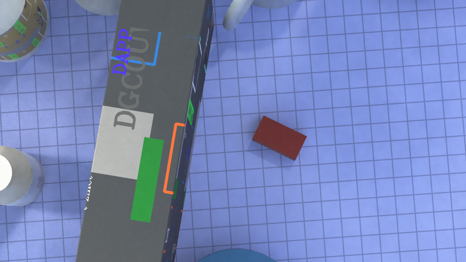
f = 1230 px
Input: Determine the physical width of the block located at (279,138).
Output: About 2.3 cm across.
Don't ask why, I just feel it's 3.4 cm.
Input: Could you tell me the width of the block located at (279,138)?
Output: Close to 2.3 cm.
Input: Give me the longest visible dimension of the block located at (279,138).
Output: My estimate is 4 cm.
